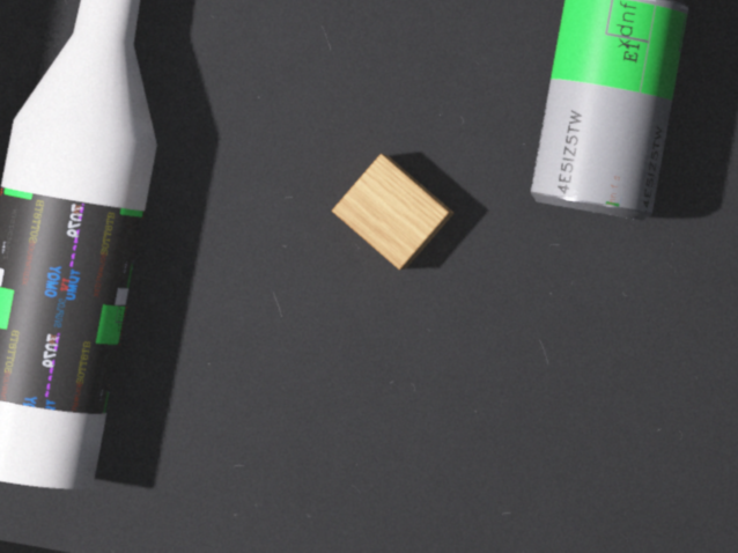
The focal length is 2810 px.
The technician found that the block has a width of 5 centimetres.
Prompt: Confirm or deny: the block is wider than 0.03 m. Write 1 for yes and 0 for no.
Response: 1

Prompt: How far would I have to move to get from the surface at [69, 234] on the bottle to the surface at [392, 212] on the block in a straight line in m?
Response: 0.17

